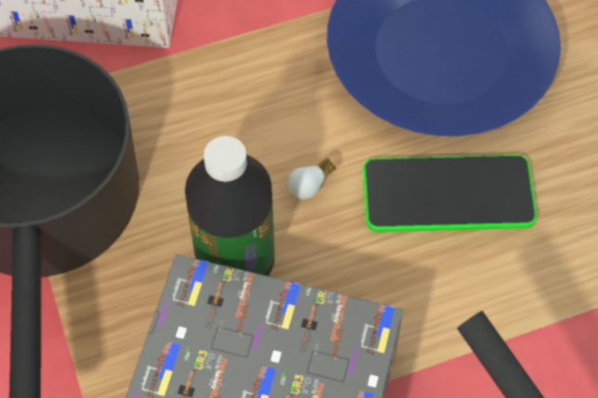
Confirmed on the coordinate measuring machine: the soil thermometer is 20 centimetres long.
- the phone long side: 14 centimetres.
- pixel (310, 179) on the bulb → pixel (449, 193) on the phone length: 12 centimetres.
